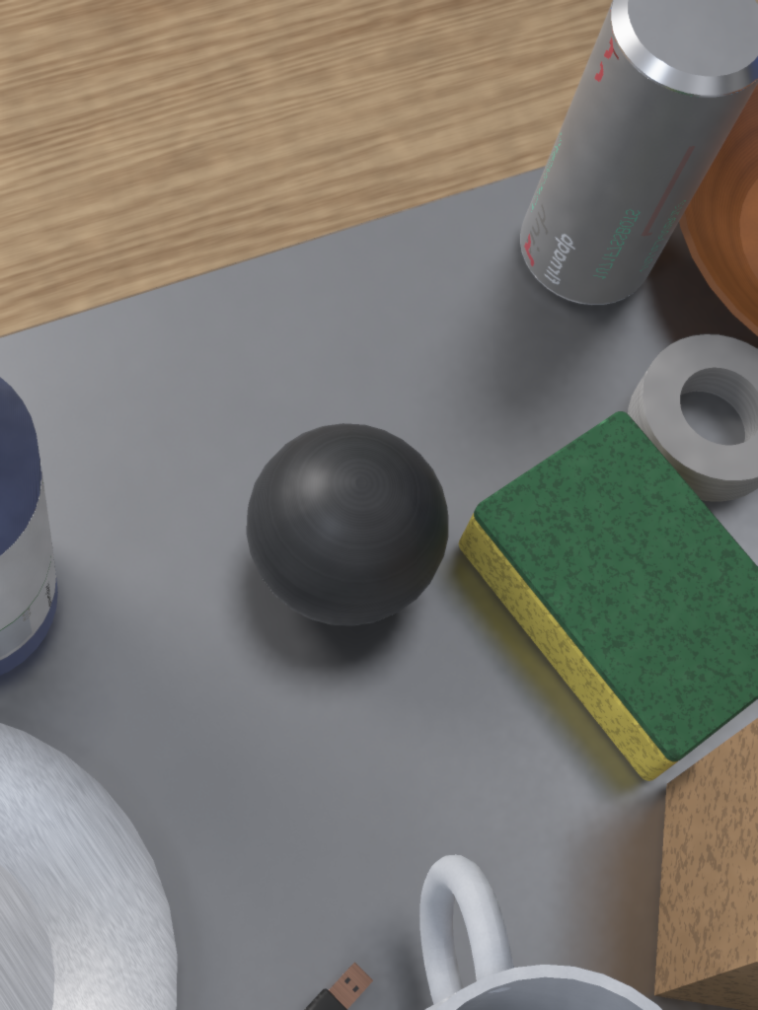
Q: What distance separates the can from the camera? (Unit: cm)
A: 49.5
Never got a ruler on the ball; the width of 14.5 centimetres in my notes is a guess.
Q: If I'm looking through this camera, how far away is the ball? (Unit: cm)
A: 46.7
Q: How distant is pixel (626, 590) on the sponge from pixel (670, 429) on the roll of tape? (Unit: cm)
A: 7.5
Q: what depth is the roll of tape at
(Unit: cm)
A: 54.9
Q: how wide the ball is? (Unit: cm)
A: 6.5
